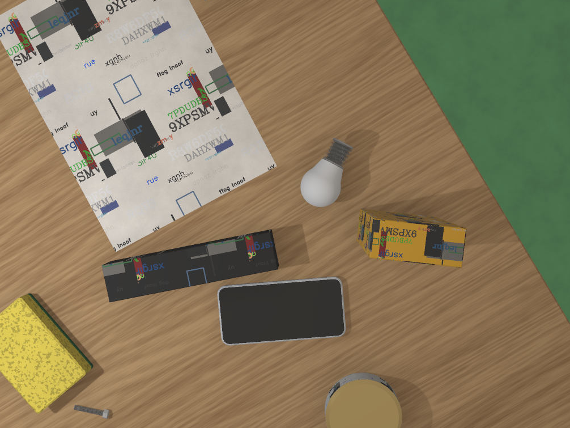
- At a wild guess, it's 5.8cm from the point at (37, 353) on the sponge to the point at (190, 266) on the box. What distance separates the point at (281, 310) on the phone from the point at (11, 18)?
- 45cm
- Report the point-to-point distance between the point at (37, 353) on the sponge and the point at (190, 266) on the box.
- 20.1cm
